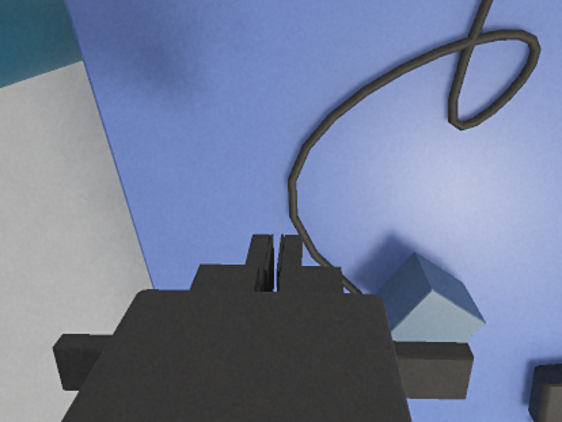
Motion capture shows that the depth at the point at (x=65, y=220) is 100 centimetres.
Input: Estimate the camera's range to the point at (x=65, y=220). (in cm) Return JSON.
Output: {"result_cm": 100}
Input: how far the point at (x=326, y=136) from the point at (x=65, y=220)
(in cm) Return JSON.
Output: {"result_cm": 90.2}
